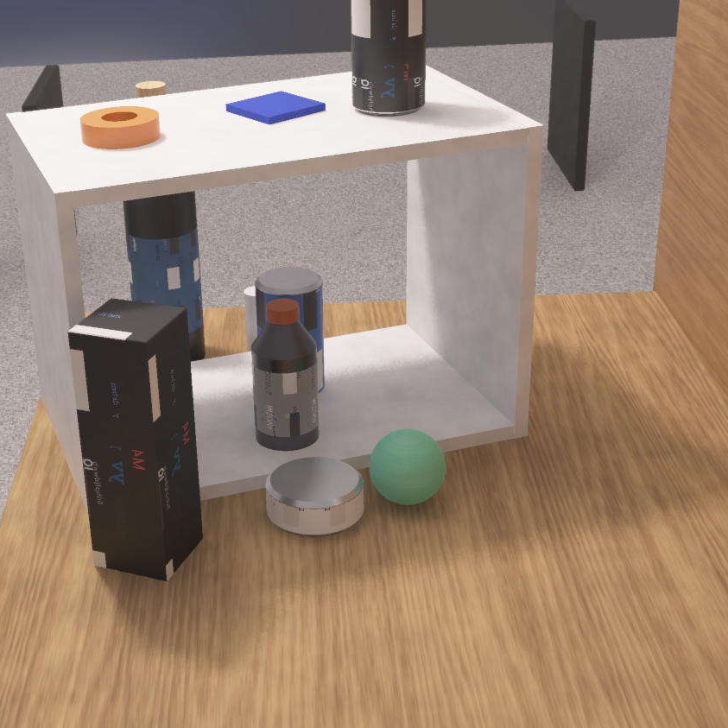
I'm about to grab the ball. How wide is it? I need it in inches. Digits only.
2.5

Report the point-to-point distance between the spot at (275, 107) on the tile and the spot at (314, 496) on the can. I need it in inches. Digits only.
14.1

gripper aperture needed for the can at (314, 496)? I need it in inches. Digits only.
3.2

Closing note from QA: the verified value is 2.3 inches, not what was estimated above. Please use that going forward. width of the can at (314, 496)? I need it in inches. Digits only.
2.3

